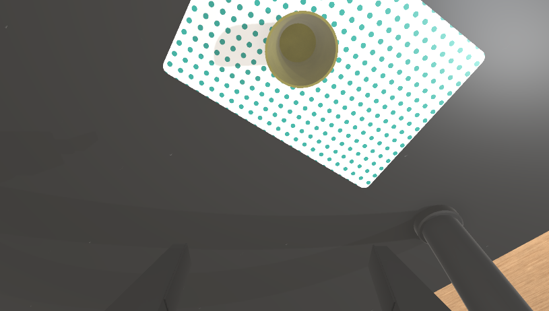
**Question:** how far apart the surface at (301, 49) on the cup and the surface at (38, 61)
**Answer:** 42.4 cm

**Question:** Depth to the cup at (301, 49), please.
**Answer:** 44.7 cm

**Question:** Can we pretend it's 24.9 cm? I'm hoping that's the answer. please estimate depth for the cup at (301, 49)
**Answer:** 44.7 cm

